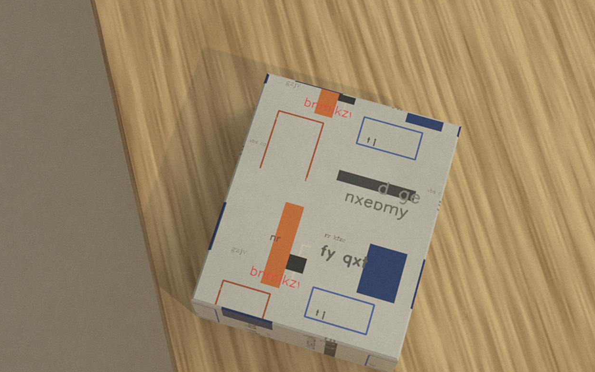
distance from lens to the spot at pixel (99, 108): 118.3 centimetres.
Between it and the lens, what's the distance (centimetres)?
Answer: 118.3
